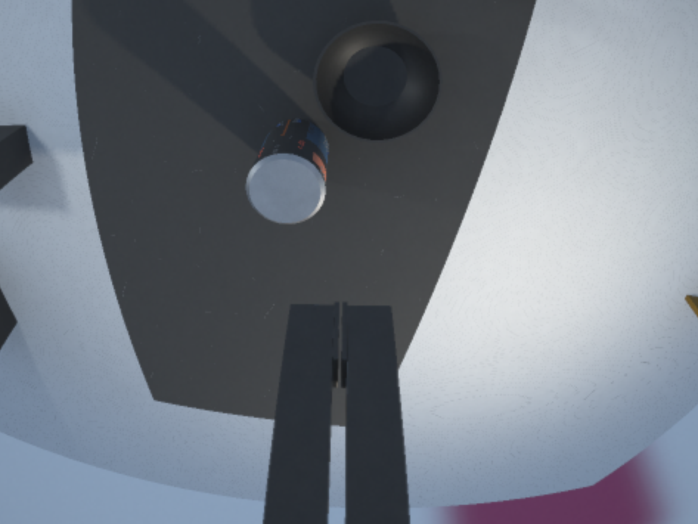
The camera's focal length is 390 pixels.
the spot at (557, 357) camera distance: 2087 millimetres.
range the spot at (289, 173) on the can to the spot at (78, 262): 1772 millimetres.
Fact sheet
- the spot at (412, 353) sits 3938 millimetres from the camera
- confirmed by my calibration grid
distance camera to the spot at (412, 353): 3938 millimetres.
